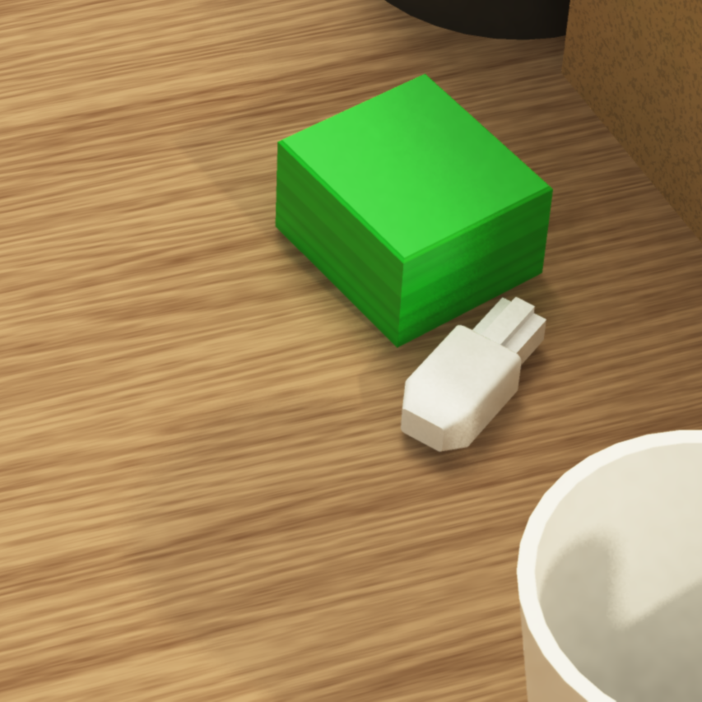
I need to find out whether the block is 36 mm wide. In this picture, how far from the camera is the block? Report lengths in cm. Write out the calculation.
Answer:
True span ≈ 5.7 cm
Endpoints: (325, 119), (501, 294)
Span in the image = sqrt((501 - 325)^2 + (294 - 119)^2) = 248 px
Focal length ≈ 2680 px
Distance from the camera = focal length * true span / span in the image = 2680 * 5.7 / 248 = 61.6 cm
